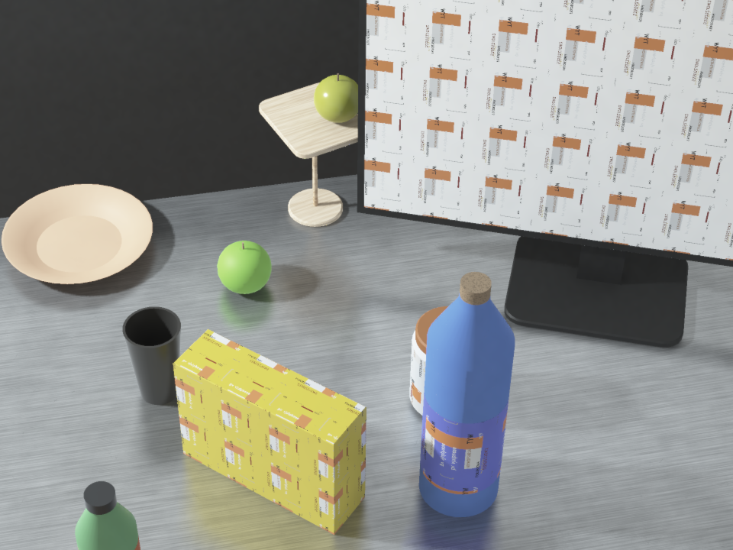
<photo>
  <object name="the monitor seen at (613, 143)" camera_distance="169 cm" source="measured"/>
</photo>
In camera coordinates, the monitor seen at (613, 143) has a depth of 169 cm.
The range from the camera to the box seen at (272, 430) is 152 cm.
